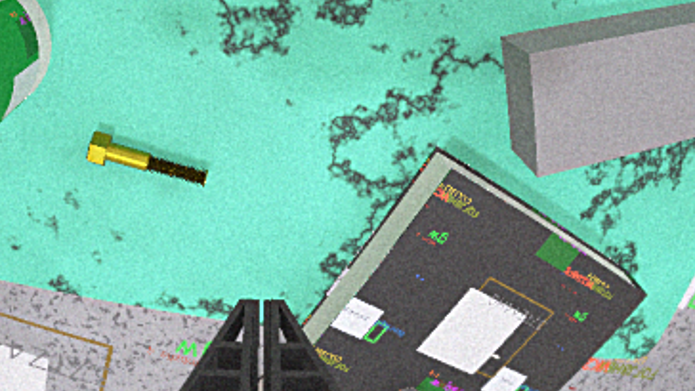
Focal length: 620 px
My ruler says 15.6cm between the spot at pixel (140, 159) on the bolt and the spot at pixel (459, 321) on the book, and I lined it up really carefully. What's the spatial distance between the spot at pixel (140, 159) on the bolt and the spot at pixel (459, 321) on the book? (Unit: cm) 15.6cm.
